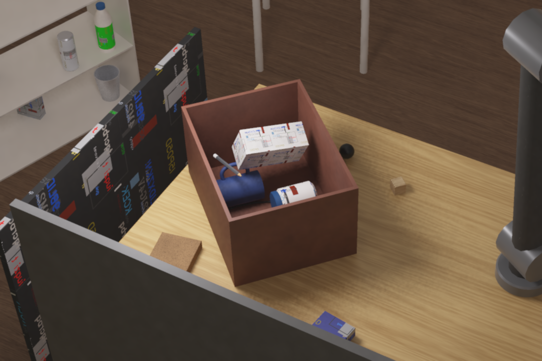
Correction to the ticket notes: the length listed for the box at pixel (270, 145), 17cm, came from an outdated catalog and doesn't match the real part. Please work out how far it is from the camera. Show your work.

Physical size ≈ 17.9 cm
Edges: (233, 151), (307, 139)
Apparent size = √((307 - 233)² + (151 - 139)²) = 75 px
Focal length ≈ 1150 px
Depth = focal length × physical size / apparent size = 1150 × 17.9 / 75 = 274.5 cm
